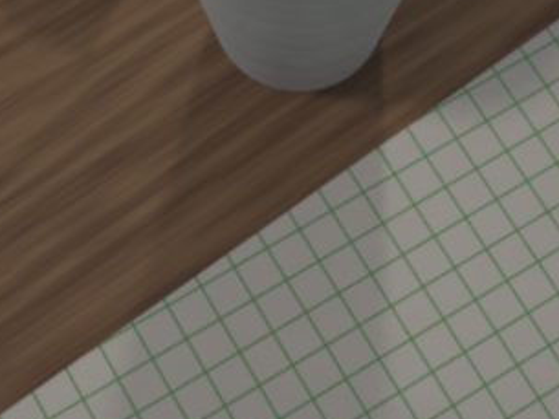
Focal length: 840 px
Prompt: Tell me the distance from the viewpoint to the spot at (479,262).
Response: Approximately 275 millimeters

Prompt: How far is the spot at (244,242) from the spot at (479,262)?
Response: Approximately 78 millimeters

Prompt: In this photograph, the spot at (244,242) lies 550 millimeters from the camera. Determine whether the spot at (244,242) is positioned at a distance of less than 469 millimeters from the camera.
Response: No

